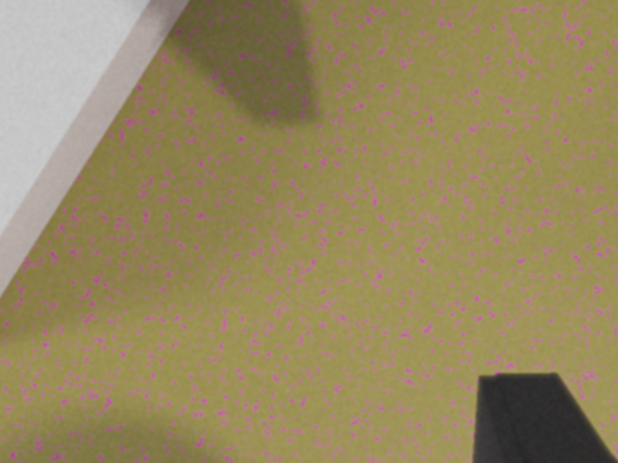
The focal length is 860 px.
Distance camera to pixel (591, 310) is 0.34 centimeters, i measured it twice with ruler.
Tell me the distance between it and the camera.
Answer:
0.34 centimeters can't be right. It looks like about 19 centimeters.
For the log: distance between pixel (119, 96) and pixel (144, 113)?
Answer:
1 centimeter
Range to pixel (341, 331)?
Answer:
18.9 centimeters
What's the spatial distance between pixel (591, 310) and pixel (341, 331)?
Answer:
5.6 centimeters
